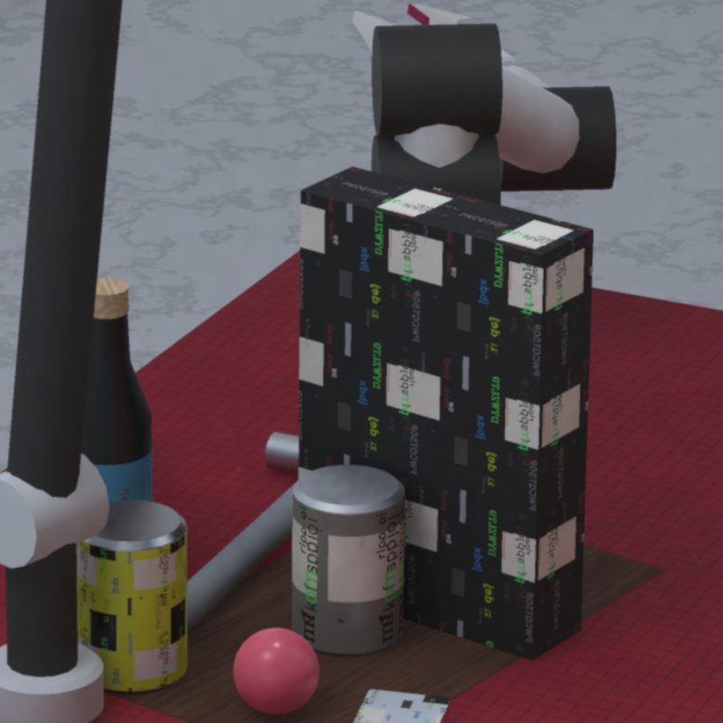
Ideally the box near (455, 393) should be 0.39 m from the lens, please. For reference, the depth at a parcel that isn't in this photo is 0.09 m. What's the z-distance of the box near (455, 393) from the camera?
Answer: 3.19 m
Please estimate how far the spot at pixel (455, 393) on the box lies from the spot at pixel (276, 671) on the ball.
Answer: 0.23 m
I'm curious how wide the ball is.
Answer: 0.05 m
